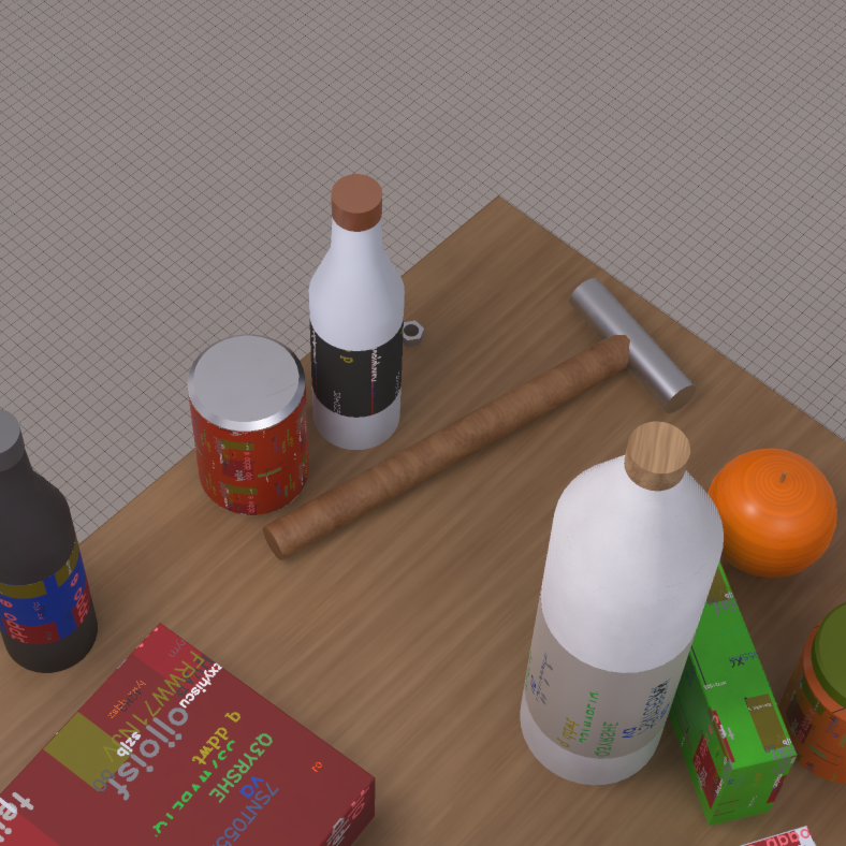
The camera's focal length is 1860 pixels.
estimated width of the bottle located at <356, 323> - 6 cm
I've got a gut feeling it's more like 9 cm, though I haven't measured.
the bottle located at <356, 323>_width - 6 cm
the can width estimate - 7 cm
